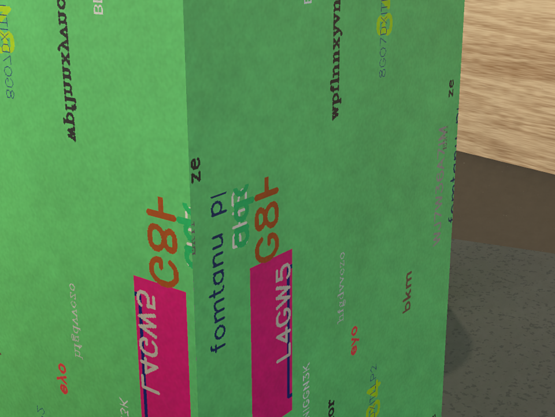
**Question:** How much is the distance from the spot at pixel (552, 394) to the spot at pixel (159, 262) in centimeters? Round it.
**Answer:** 19

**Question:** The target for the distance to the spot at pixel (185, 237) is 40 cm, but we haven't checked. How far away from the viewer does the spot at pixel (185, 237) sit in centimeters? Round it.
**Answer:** 14

